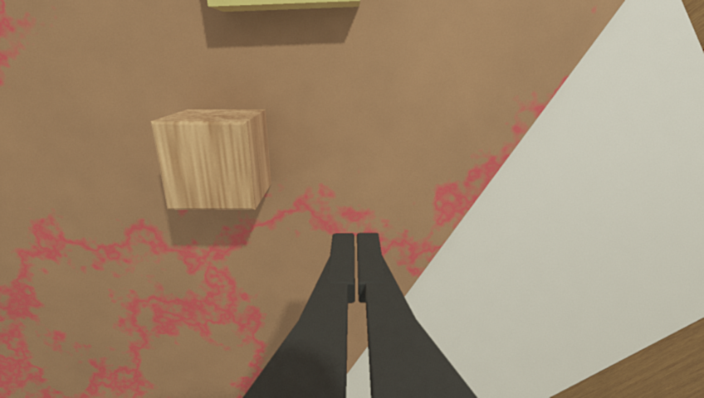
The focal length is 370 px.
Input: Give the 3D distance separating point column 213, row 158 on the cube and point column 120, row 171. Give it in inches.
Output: roughly 3.4 inches
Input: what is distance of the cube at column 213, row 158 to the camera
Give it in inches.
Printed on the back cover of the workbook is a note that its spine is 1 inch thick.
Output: Depth: 6.8 inches.
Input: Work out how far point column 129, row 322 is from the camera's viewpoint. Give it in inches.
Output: Estimated at 10.1 inches.
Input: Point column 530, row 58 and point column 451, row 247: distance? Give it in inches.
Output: It's about 4.7 inches.
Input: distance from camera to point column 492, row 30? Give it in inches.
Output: 7.6 inches, roughly.
